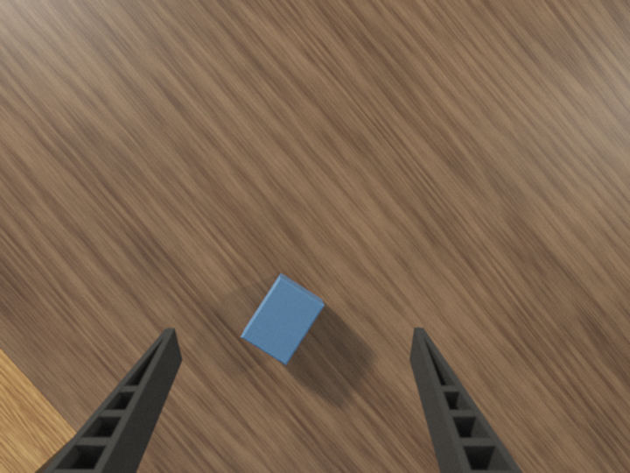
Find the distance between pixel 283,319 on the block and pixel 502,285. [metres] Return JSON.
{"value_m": 0.17}
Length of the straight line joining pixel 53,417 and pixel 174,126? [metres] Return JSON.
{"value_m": 1.09}
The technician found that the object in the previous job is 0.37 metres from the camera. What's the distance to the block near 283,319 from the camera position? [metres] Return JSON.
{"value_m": 0.25}
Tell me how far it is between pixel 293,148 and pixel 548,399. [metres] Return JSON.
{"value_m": 0.27}
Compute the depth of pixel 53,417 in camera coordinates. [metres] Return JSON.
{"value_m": 0.99}
